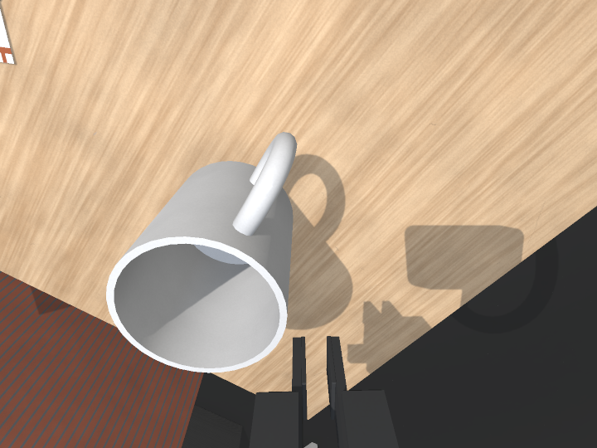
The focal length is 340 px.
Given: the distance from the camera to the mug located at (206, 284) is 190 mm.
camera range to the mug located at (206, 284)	190 mm
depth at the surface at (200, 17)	152 mm
